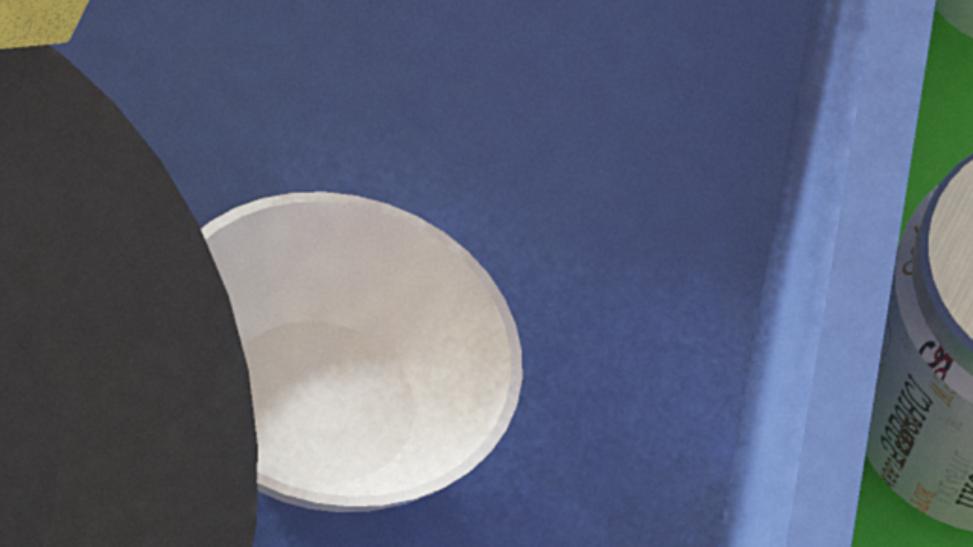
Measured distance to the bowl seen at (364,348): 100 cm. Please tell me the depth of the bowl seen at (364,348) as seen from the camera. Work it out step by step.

Distance ≈ 100.0 cm (your figure)
Answer: 100.0 cm
